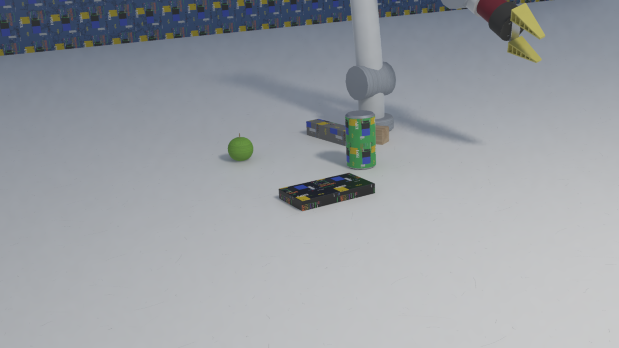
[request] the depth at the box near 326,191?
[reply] 53.5 in
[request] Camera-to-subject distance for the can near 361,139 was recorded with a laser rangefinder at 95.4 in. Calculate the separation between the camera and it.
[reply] 95.4 in
